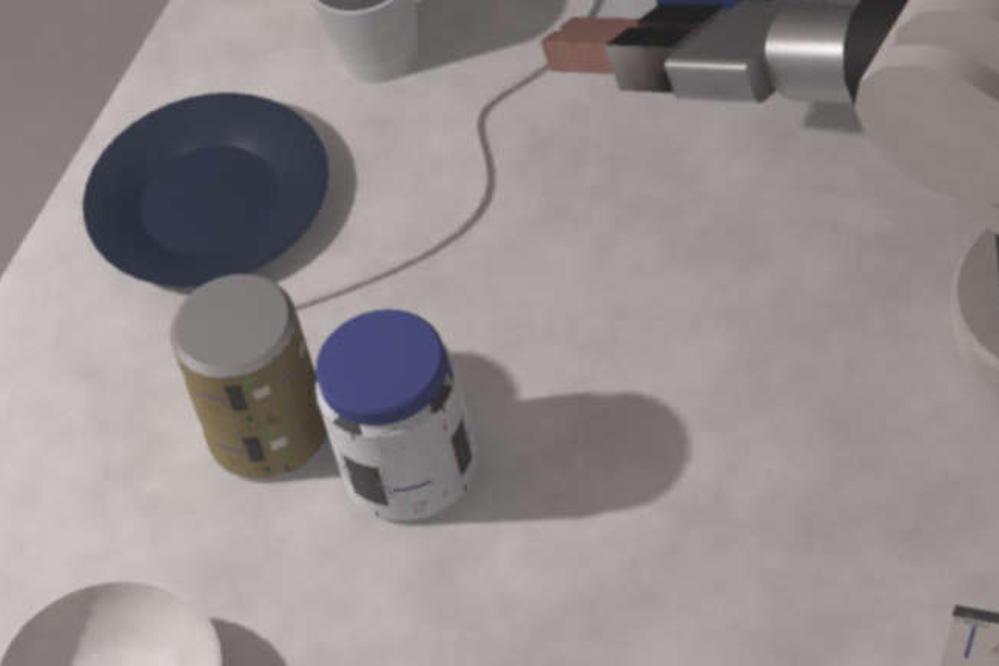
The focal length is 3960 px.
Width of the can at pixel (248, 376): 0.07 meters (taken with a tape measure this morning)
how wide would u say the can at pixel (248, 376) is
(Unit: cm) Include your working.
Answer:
Physical size ~ 7.0 cm (your figure)
So the width is 7.0 cm.
